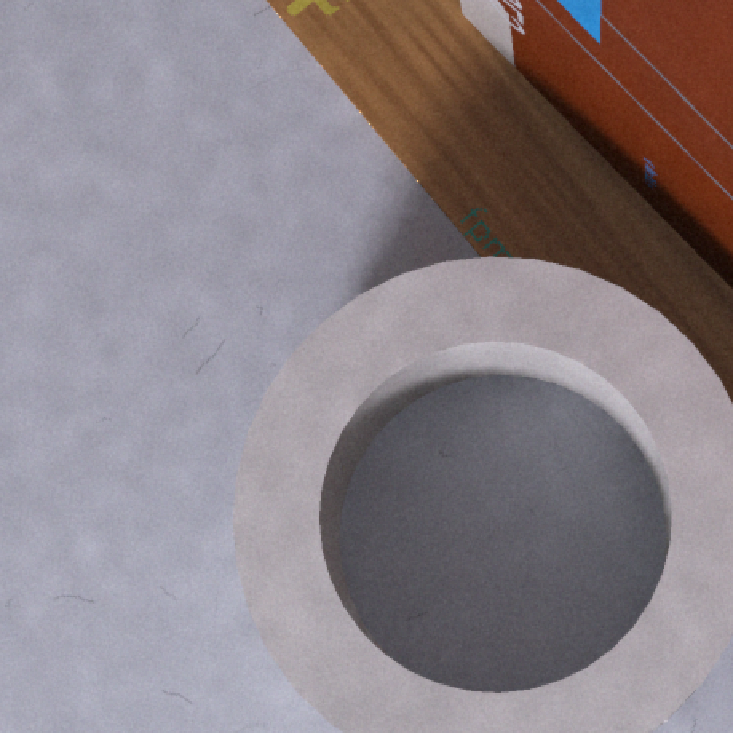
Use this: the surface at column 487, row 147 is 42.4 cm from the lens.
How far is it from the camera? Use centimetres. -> According to the information above, 42.4 cm.
